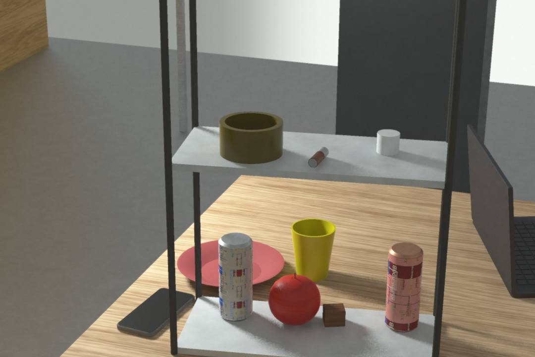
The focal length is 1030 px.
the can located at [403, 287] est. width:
5 centimeters.
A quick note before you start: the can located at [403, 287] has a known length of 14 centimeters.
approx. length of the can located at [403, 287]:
14 centimeters.
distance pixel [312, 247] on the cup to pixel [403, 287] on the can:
23 centimeters.
